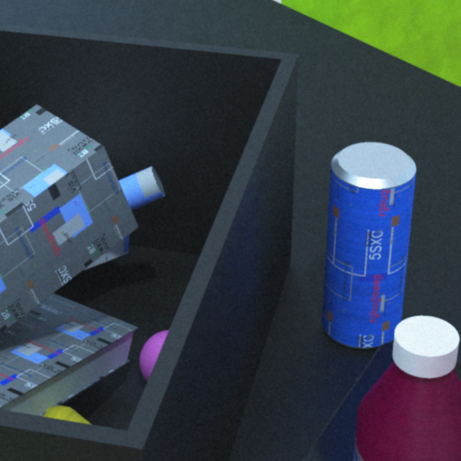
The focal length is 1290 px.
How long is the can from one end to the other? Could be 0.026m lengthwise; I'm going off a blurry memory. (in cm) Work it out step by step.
Distance from the camera ≈ 83.8 cm
Endpoints: (359, 348), (375, 143)
Apparent size = √((375 − 359)² + (348 − 143)²) = 206 px
Physical size = distance from the camera × apparent size / focal length = 83.8 × 206 / 1290 = 13.4 cm
